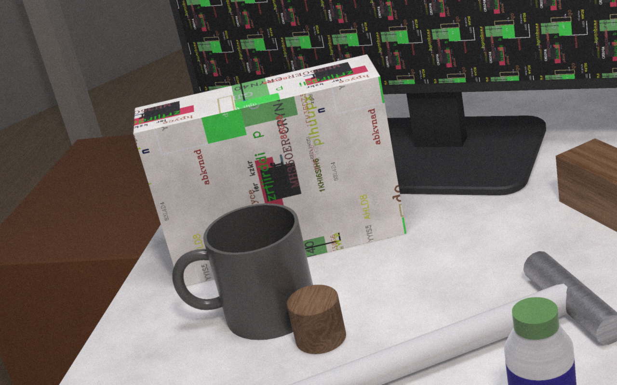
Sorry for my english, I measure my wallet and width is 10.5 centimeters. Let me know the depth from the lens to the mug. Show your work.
True size ≈ 12.0 cm
Edges: (176, 291), (307, 261)
Size in the image = sqrt((307 - 176)^2 + (291 - 261)^2) = 134 px
Focal length ≈ 970 px
Distance from the camera = focal length * true size / size in the image = 970 * 12.0 / 134 = 86.9 cm
